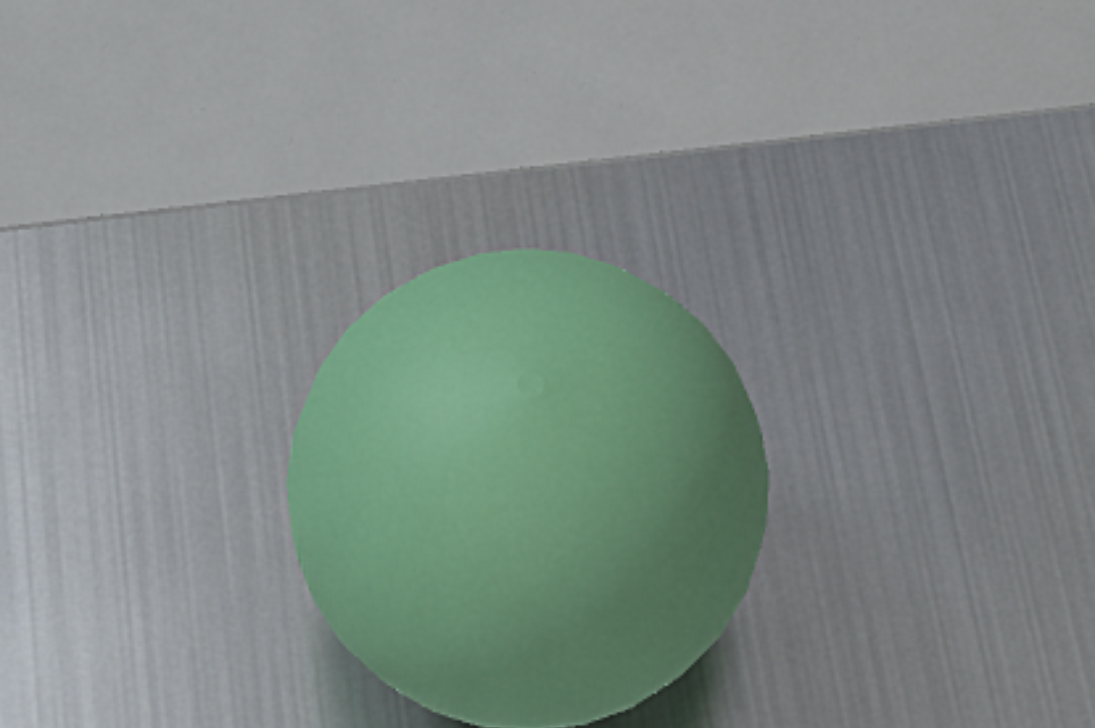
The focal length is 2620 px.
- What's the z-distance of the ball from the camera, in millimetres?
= 281
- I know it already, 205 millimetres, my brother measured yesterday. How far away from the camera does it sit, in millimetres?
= 205
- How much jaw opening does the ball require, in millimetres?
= 40
